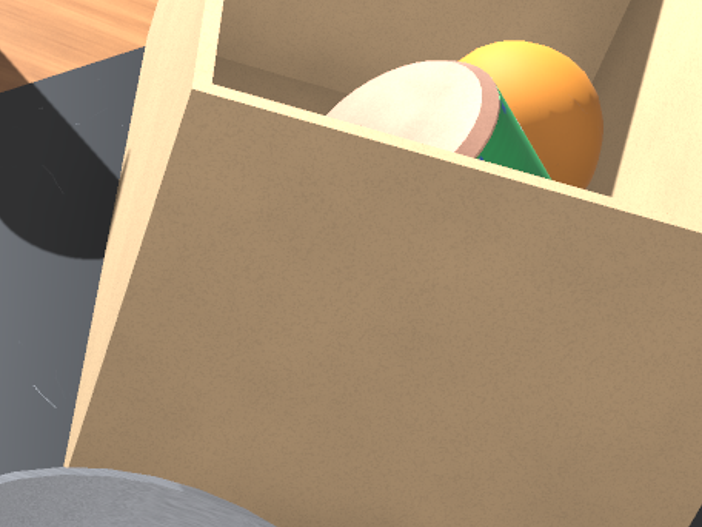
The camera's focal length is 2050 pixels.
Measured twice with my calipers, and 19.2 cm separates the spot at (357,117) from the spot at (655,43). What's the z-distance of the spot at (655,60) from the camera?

That's 77.7 cm.

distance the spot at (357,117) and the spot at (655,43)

Using the given value, 19.2 cm.

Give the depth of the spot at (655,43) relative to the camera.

Depth: 78.3 cm.

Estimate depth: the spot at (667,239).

That's 56.4 cm.

